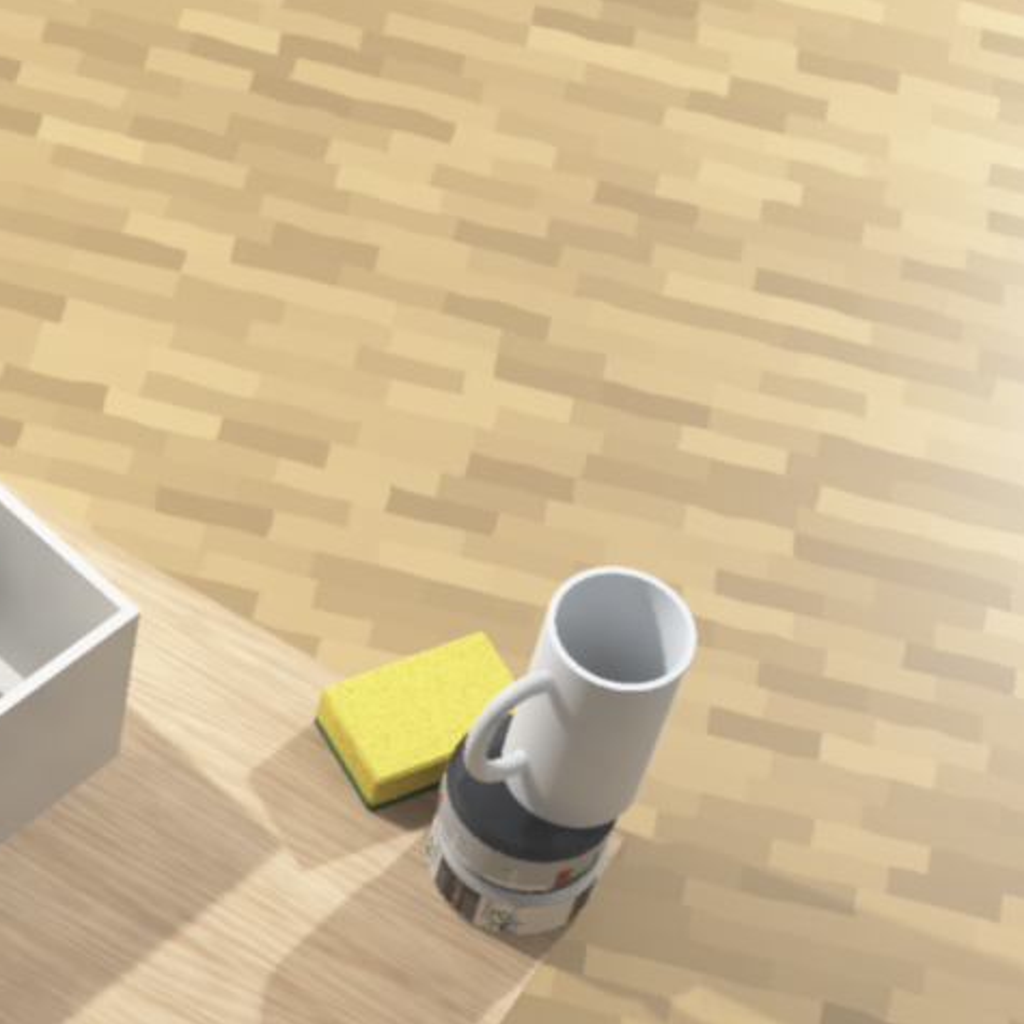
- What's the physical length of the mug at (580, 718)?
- 0.12 meters.
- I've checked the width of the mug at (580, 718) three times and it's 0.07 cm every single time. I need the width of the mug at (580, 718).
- That 0.07 cm doesn't fit this picture. I'd estimate 0.07 meters.
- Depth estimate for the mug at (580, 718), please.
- 1.55 meters.
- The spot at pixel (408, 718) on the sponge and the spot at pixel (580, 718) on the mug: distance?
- 0.16 meters.
